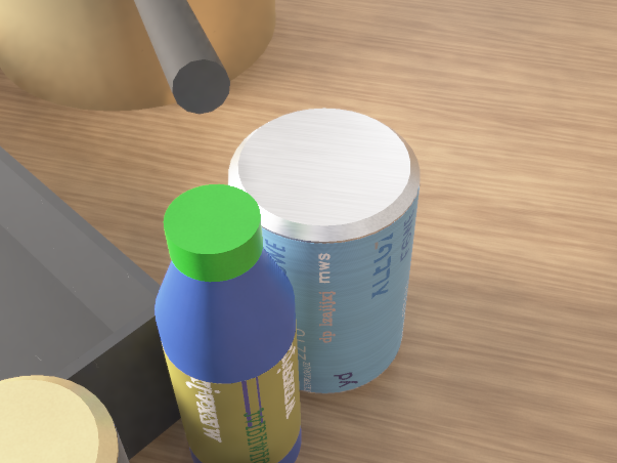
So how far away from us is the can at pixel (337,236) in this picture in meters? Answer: 0.292 m
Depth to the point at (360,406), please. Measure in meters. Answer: 0.366 m
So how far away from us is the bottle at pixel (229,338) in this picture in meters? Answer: 0.266 m
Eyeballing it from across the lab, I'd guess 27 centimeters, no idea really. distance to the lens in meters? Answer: 0.266 m
